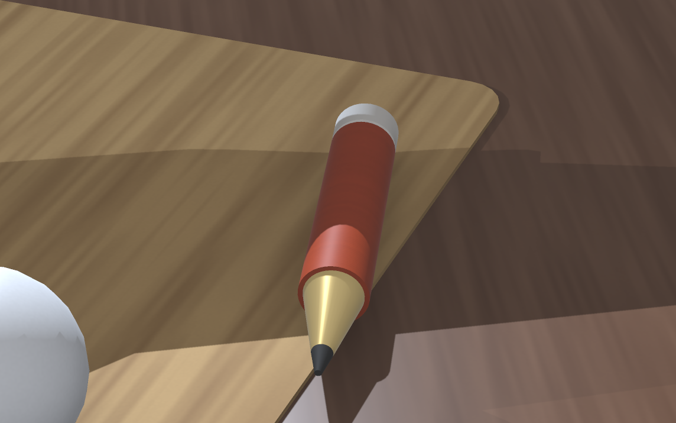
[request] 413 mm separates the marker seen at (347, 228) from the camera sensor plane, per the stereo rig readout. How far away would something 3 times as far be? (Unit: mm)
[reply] That comes to 1239 mm.
